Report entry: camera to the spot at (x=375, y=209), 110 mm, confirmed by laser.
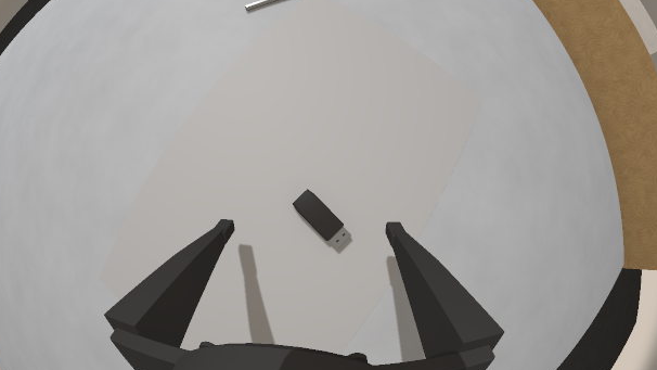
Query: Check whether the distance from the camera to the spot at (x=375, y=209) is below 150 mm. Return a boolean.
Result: true
